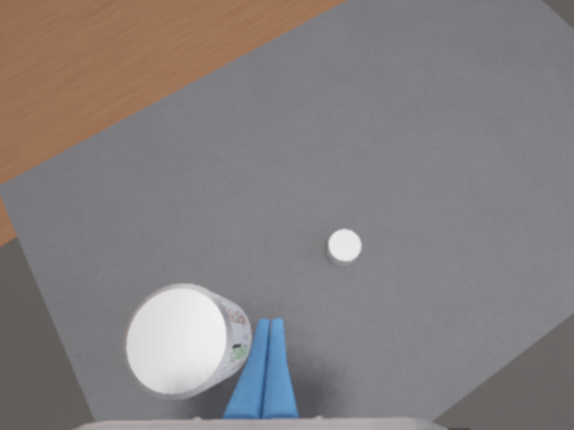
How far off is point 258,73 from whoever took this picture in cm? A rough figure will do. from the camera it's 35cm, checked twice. 35cm
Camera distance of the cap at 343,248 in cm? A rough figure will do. 28cm
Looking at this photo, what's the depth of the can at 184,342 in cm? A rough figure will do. 21cm
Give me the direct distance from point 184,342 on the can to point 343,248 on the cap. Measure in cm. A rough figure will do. 13cm
